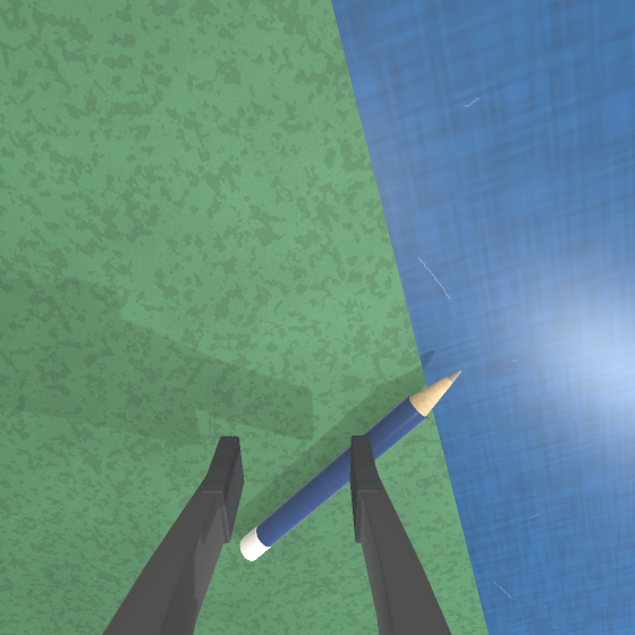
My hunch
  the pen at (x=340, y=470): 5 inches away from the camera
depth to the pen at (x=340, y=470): 6 inches.
